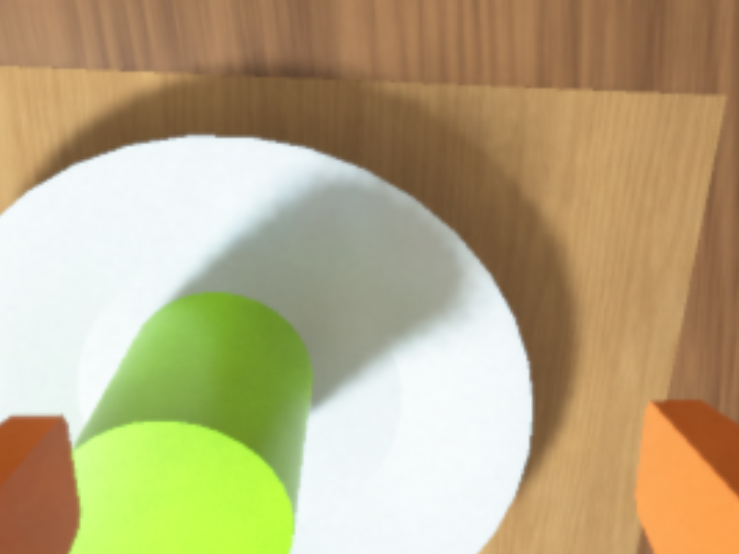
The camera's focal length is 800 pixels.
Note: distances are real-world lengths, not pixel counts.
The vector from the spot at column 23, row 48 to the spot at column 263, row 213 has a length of 87 millimetres.
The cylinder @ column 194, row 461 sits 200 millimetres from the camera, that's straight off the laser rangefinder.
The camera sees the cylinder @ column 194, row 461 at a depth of 200 millimetres.
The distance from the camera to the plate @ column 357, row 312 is 265 millimetres.
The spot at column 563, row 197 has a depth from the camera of 253 millimetres.
